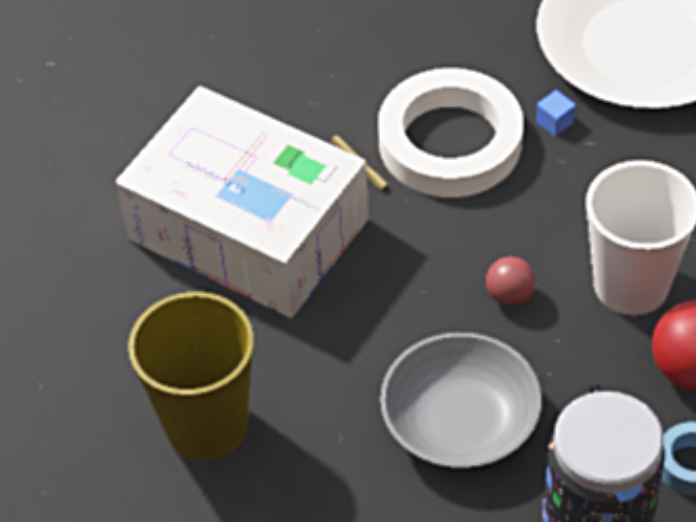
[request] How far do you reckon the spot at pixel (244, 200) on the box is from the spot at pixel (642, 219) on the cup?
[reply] About 29 centimeters apart.
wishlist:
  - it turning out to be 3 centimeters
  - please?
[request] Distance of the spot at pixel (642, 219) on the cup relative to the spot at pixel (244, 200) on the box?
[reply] 29 centimeters
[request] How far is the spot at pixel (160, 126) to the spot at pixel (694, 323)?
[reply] The distance is about 47 centimeters.
